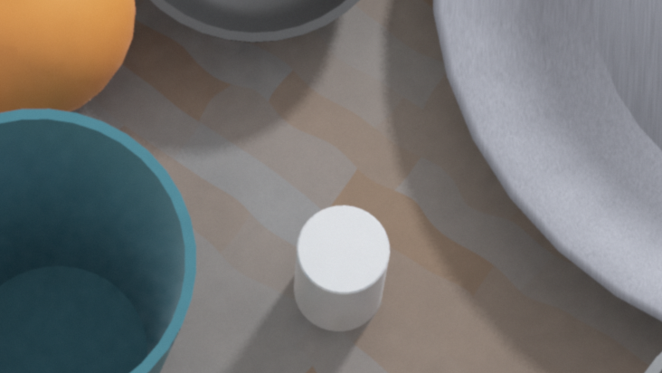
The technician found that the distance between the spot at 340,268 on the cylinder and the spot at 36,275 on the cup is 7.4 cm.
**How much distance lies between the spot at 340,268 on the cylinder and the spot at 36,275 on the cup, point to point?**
7.4 cm

